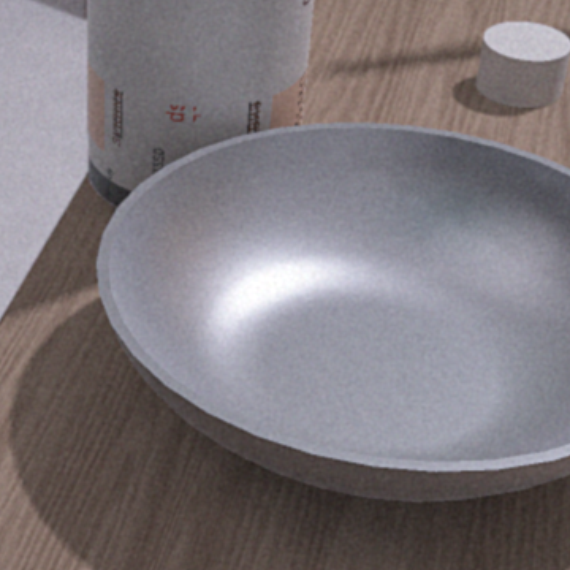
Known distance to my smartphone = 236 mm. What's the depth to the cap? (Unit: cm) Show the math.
True size ≈ 2.9 cm
Opposite edges: (480, 57), (566, 72)
Size in the image = √((566 - 480)² + (72 - 57)²) = 87 px
Focal length ≈ 1520 px
Depth = focal length × true size / size in the image = 1520 × 2.9 / 87 = 50.7 cm
